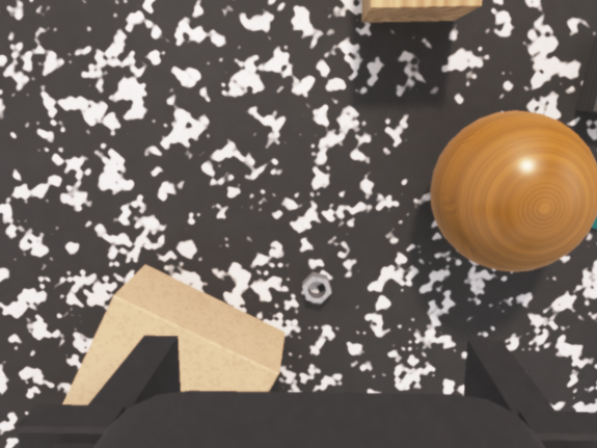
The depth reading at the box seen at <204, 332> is 231 millimetres.
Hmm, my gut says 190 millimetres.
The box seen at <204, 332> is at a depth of 231 millimetres.
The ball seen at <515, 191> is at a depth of 183 millimetres.
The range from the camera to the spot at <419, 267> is 259 millimetres.
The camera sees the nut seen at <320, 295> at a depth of 260 millimetres.
